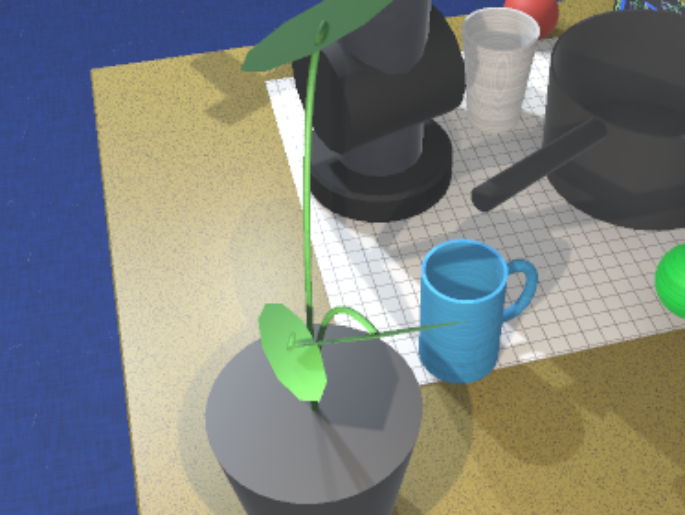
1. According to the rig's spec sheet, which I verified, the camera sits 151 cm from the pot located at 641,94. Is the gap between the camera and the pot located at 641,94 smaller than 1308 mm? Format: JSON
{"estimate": false}
